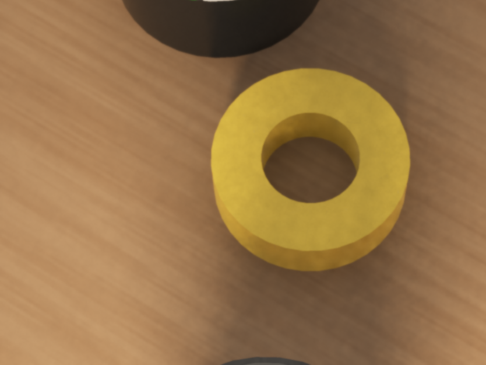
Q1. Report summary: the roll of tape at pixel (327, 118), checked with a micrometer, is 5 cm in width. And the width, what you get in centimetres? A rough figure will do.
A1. No need to estimate: it's 5 cm.

